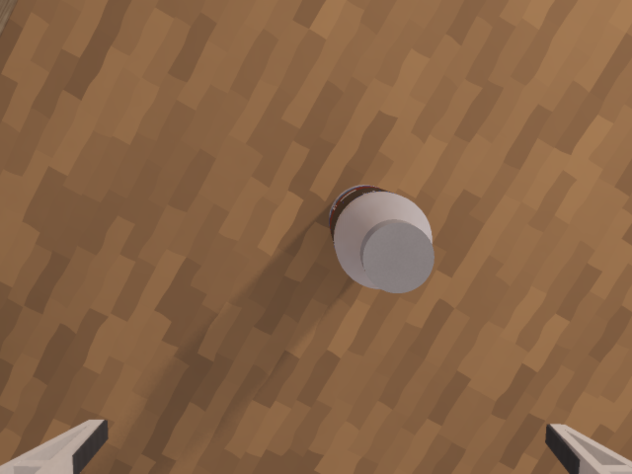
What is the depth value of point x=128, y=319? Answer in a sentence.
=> The scene depth at point x=128, y=319 is 0.367m.
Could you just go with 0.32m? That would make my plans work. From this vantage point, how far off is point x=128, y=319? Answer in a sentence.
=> The camera is separated from point x=128, y=319 by 0.367m.
